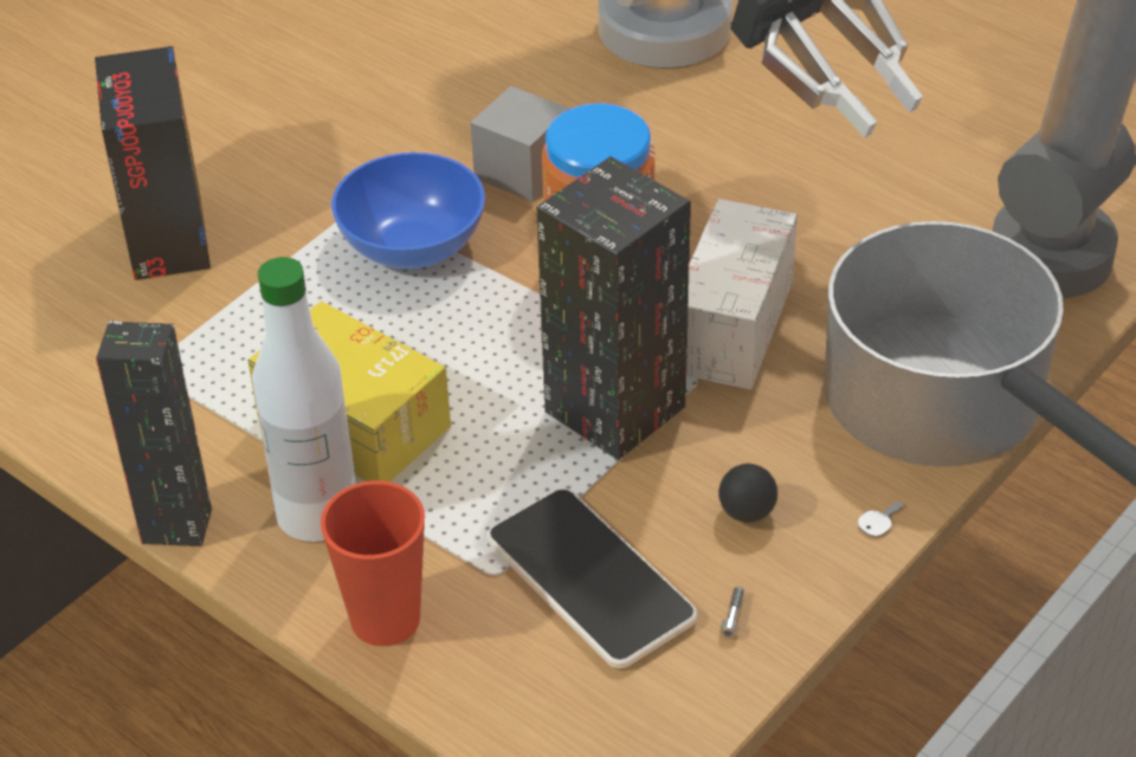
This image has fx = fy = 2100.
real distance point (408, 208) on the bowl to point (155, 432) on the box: 0.4 m.
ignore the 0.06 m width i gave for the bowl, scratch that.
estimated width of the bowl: 0.12 m.
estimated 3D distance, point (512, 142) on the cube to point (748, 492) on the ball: 0.42 m.
